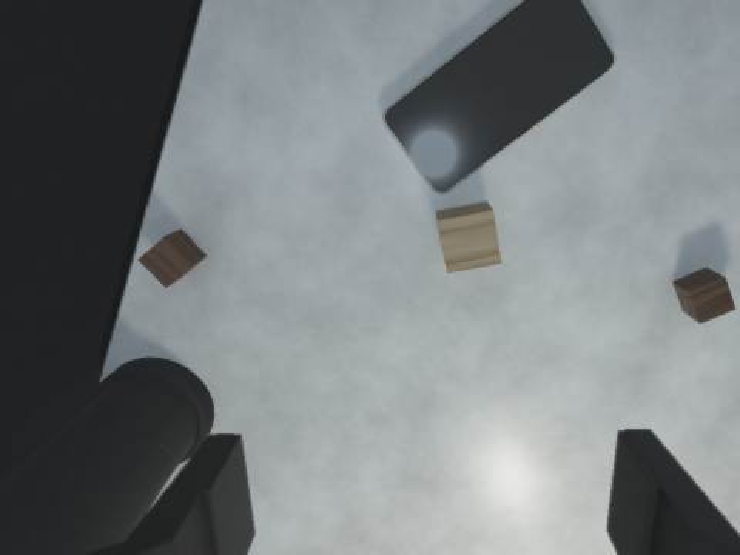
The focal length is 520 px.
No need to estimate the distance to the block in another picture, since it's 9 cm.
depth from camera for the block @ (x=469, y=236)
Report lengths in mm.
340 millimetres
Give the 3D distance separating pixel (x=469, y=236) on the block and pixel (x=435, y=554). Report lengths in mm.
300 millimetres
